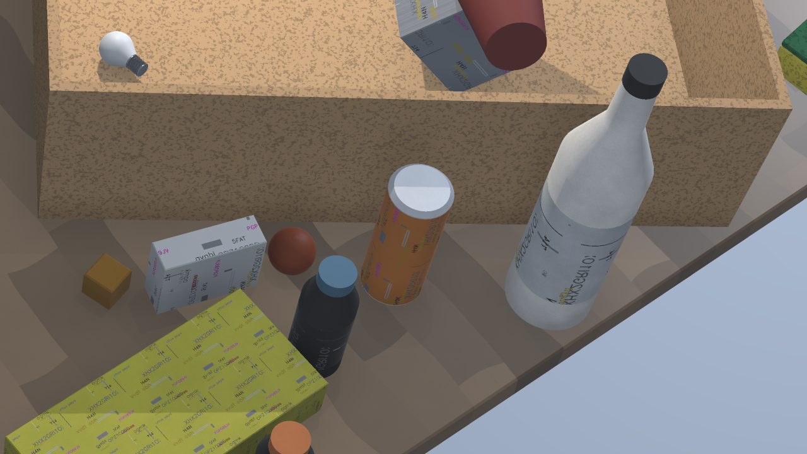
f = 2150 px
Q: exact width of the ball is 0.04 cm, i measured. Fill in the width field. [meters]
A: I think there's been a mix-up: it looks like 0.04 m, not 0.04 cm.
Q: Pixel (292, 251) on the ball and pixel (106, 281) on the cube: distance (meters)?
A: Close to 0.15 m.
